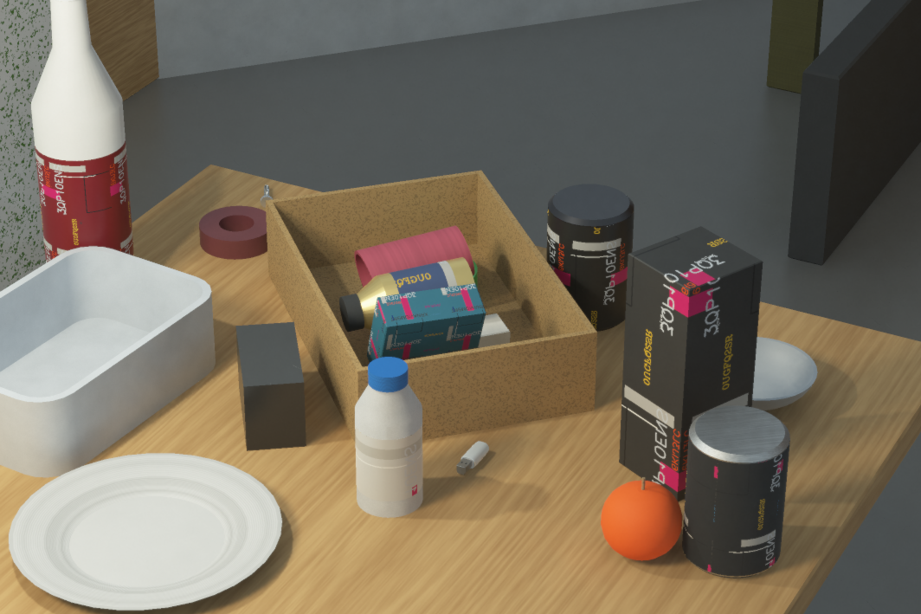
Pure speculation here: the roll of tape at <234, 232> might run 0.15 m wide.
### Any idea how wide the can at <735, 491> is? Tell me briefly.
0.07 m or so.

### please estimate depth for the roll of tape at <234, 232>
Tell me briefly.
The depth is 2.22 m.

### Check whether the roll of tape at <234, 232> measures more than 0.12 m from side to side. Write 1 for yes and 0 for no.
0

